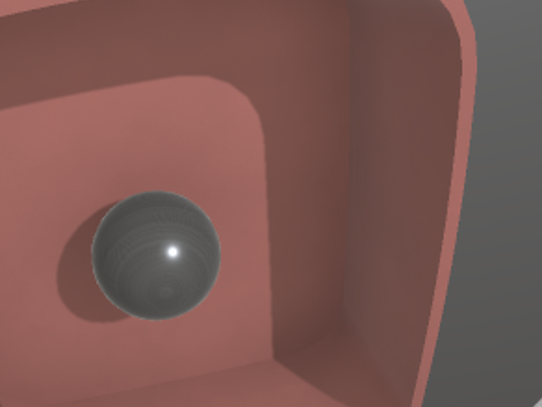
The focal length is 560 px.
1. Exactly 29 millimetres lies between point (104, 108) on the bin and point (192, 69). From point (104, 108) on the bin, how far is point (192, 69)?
29 millimetres
